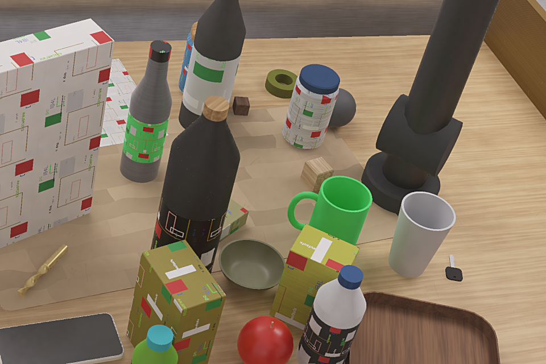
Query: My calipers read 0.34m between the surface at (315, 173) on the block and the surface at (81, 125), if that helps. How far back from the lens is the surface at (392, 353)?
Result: Around 1.2m.
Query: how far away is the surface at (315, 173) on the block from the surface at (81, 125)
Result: 0.34m.
